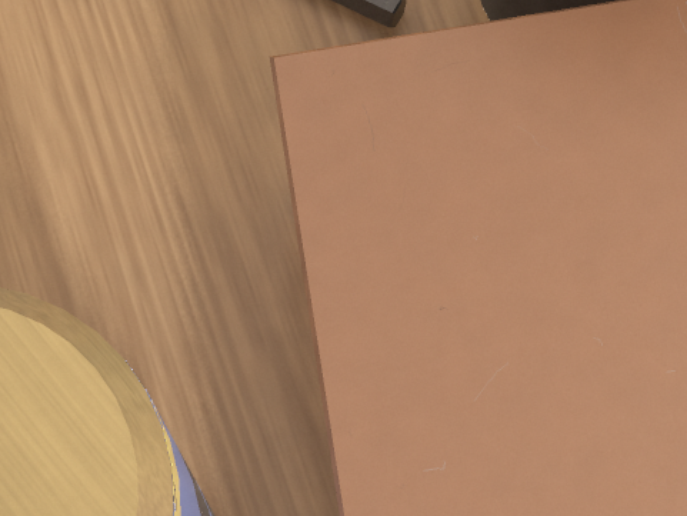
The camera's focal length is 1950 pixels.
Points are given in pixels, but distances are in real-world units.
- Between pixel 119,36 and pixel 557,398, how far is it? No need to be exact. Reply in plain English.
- About 15cm.
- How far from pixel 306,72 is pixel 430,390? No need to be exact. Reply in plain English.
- approx 6cm
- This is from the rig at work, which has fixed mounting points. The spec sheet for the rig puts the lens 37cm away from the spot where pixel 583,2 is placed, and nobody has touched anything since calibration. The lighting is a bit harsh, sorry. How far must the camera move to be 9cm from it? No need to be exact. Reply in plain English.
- Going by the figure you gave, it's 28cm.
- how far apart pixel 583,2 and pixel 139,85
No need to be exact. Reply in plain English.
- Straight line: 10cm.
